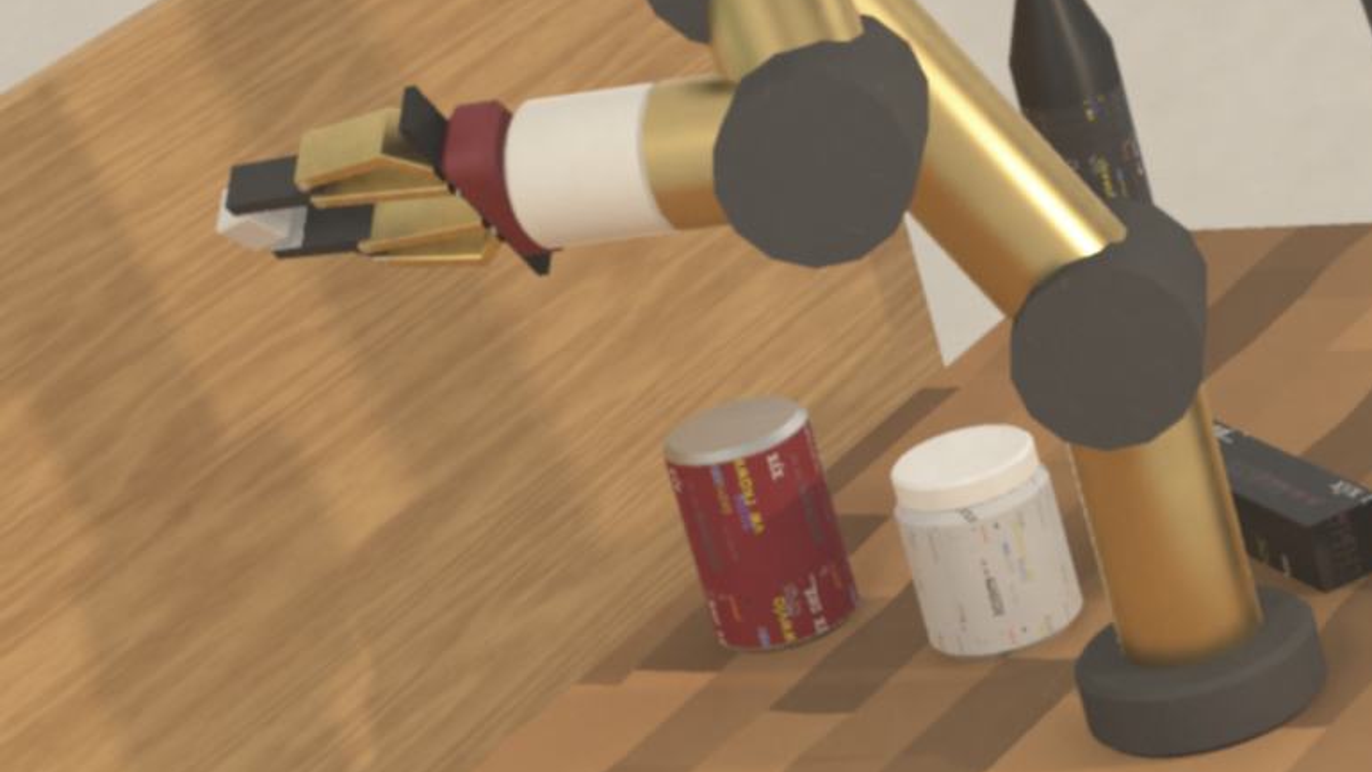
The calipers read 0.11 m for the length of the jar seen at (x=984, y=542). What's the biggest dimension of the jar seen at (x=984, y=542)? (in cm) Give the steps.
True size = 11.0 cm (from the question)
So the length is 11.0 cm.
